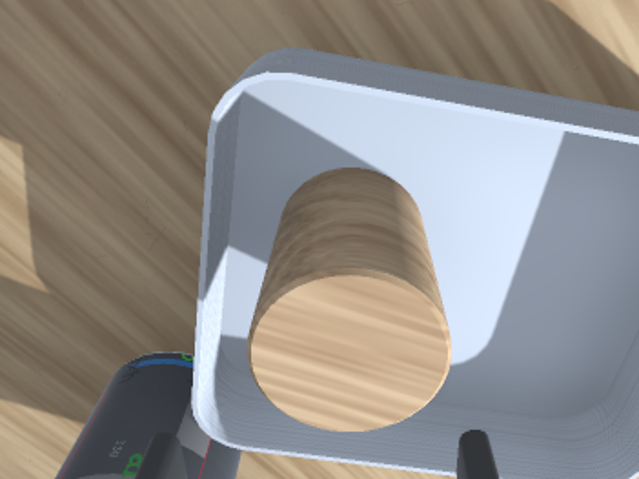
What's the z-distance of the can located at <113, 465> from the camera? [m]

Roughly 0.201m from the viewpoint.

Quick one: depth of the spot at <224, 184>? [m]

0.2m from the camera.

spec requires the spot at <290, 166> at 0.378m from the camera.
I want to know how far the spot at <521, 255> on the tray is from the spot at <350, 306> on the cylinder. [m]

Roughly 0.107m.

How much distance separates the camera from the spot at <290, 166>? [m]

The camera is 0.214m from the spot at <290, 166>.

